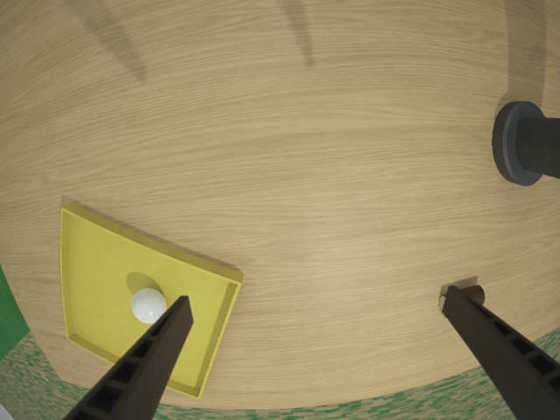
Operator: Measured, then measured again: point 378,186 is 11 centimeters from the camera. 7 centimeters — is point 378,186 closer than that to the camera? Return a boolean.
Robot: False
